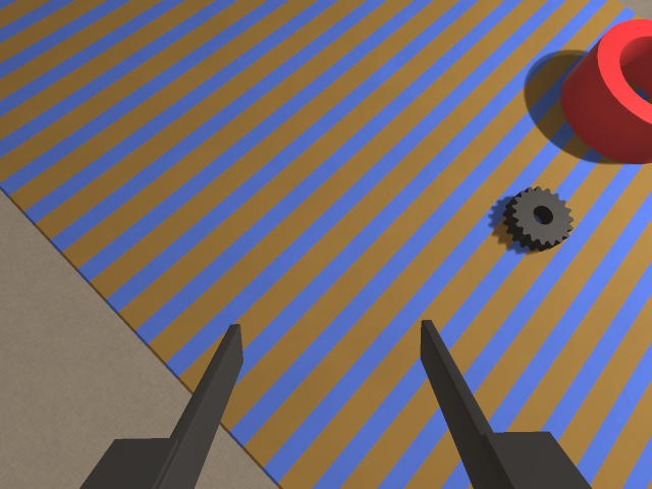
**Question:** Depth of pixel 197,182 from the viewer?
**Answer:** 32.1 centimetres

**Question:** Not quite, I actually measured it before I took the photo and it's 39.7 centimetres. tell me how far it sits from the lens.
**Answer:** 39.7 centimetres

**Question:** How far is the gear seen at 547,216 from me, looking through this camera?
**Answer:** 40.7 centimetres

